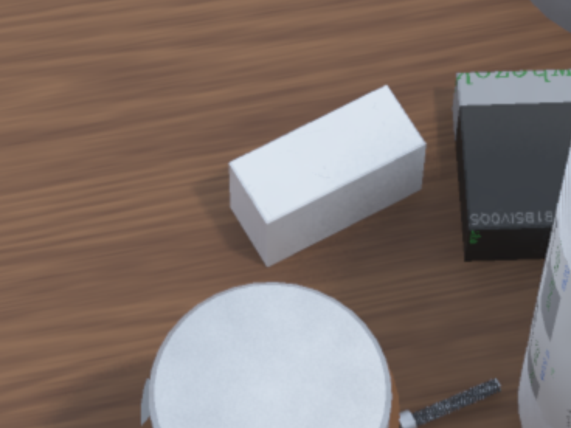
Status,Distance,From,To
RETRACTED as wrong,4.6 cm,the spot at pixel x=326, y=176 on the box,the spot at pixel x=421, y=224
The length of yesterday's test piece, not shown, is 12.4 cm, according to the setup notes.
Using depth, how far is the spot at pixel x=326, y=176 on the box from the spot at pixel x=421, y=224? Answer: 5.5 cm.
